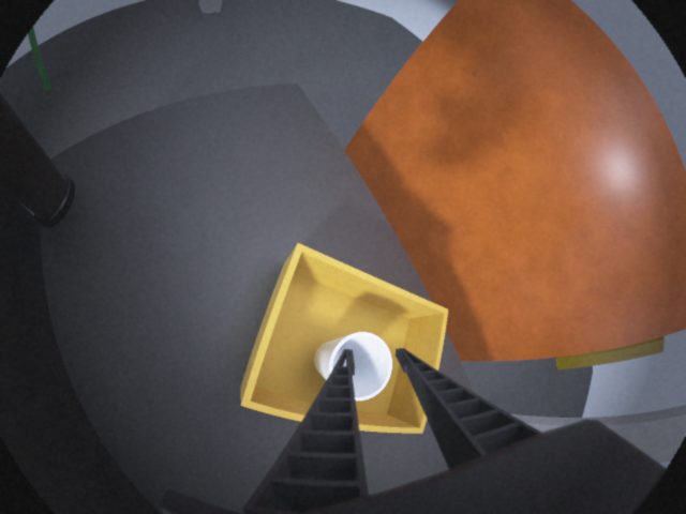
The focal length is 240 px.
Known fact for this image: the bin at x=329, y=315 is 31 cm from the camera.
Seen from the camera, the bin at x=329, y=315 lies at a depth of 31 cm.
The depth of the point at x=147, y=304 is 22 cm.
